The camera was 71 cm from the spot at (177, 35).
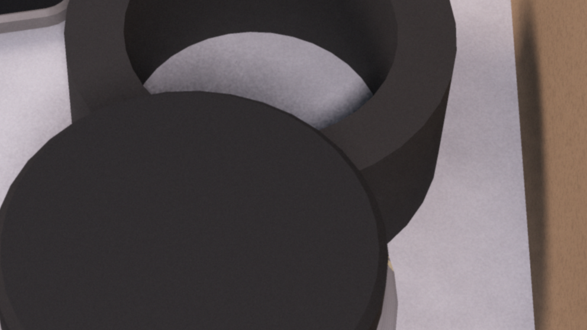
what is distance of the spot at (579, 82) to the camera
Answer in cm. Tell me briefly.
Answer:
Relative to the camera, the spot at (579, 82) sits at a depth of 58.4 cm.
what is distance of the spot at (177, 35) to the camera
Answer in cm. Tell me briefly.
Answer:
The distance between the lens and the spot at (177, 35) is 71 cm.
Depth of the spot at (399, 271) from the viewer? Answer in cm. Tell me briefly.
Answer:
The spot at (399, 271) is at a depth of 66.7 cm.
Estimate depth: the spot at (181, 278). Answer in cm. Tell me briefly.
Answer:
The spot at (181, 278) sits 45.5 cm from the camera.
